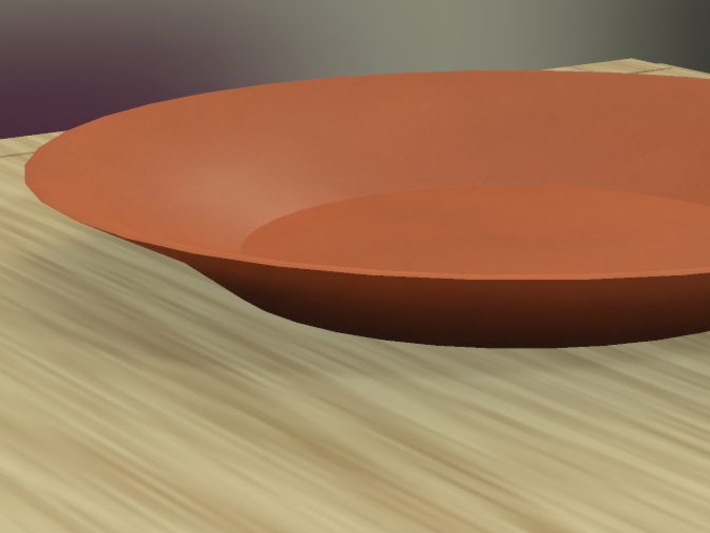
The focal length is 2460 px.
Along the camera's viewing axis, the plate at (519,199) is 50 cm out.
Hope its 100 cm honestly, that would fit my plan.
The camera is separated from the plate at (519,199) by 50 cm.
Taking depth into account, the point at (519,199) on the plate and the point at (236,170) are 6 cm apart.
